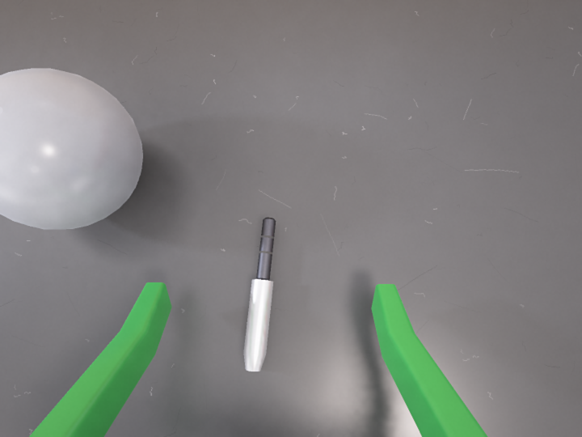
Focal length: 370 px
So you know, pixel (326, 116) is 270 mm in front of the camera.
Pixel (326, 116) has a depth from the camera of 270 mm.
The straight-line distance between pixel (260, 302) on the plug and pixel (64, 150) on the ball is 133 mm.
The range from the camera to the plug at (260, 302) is 225 mm.
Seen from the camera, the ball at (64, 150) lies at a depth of 179 mm.
